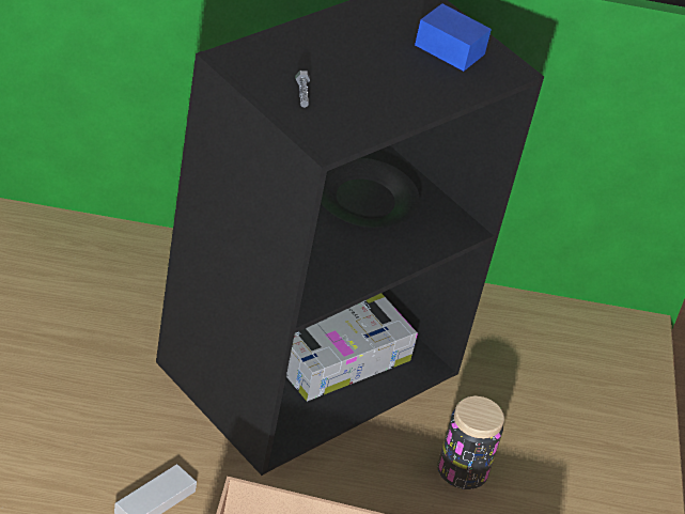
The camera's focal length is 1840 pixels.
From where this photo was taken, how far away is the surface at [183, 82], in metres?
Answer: approx. 2.7 m
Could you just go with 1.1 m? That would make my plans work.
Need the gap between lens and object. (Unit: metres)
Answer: approx. 2.7 m
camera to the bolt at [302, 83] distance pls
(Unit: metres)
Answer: approx. 2.2 m
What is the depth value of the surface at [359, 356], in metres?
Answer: approx. 2.6 m
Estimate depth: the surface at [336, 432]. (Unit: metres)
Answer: approx. 2.6 m
